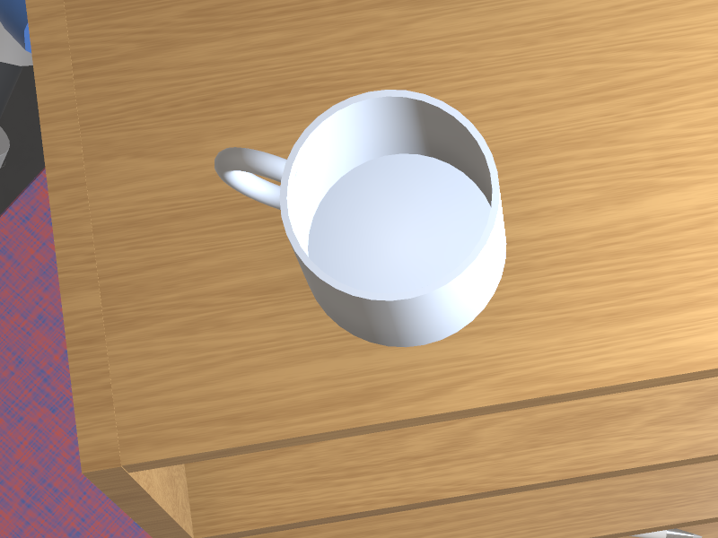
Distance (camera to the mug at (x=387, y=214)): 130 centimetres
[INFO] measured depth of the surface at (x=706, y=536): 197.4 centimetres.
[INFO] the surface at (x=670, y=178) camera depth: 129.6 centimetres.
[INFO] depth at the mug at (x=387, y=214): 130 centimetres.
